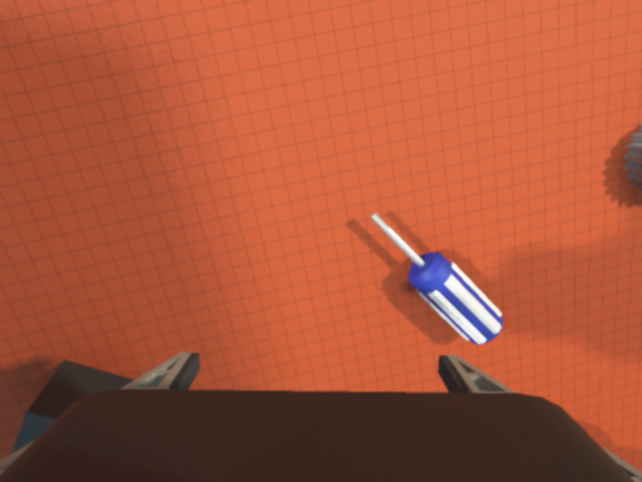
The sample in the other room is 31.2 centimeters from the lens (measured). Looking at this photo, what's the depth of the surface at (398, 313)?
About 23.1 centimeters
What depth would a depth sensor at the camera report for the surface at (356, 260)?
About 21.8 centimeters
